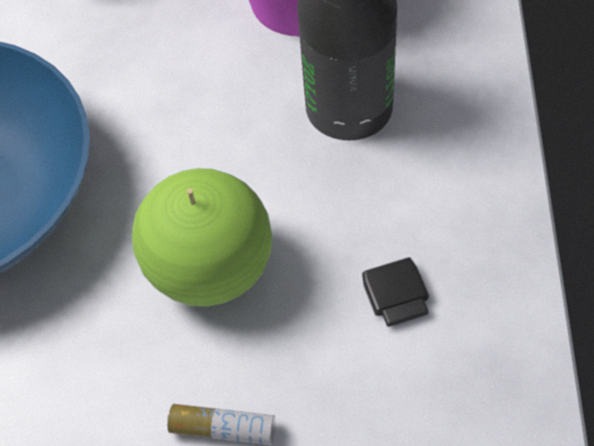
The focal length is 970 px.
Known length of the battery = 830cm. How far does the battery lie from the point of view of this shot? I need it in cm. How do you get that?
830cm can't be right, so I'll go by the picture.
Actual size ≈ 5.1 cm
Opposite edges: (168, 417), (273, 430)
Size in pixels = √((273 - 168)² + (430 - 417)²) = 106 px
Distance = focal length × actual size / size in pixels = 970 × 5.1 / 106 = 46.7 cm
